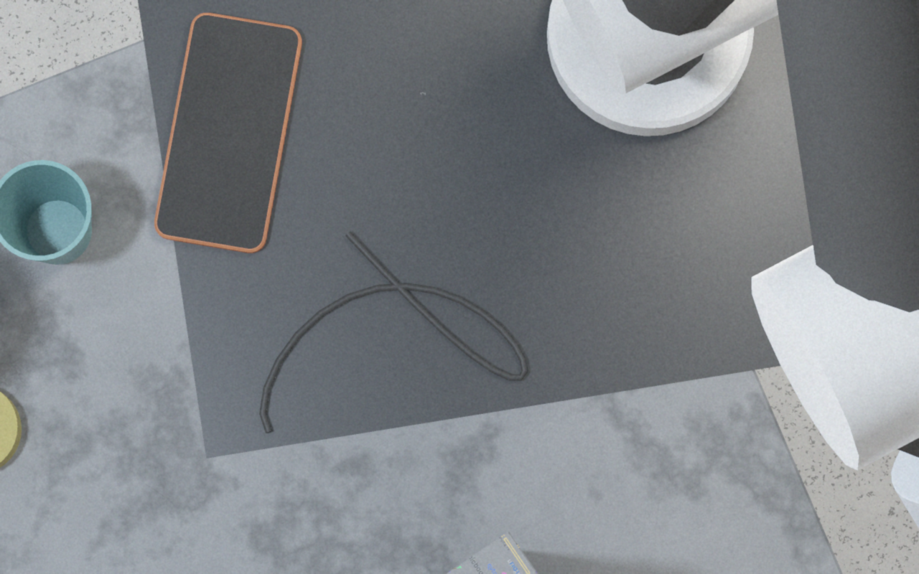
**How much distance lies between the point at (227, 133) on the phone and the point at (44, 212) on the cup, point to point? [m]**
My estimate is 0.13 m.

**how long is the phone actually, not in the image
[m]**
close to 0.16 m

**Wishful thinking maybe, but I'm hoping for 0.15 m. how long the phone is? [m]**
I'd say 0.16 m.

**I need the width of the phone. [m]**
Maybe 0.08 m.

